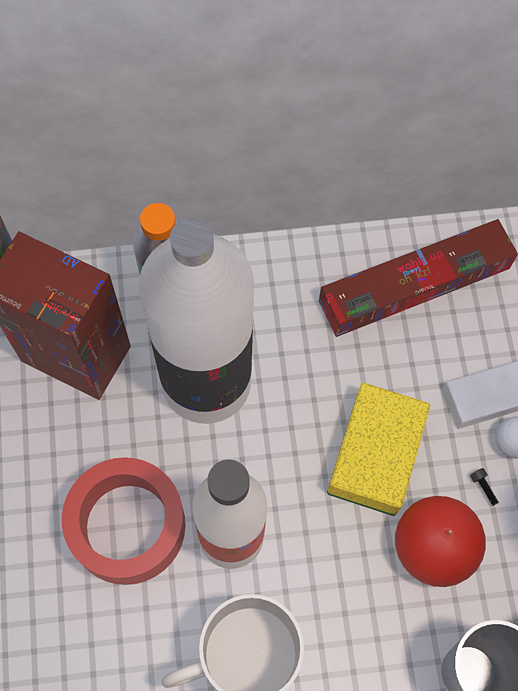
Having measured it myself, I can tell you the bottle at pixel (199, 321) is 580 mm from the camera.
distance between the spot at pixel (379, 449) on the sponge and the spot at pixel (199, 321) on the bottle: 206 mm.
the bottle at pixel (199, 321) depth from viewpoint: 580 mm.
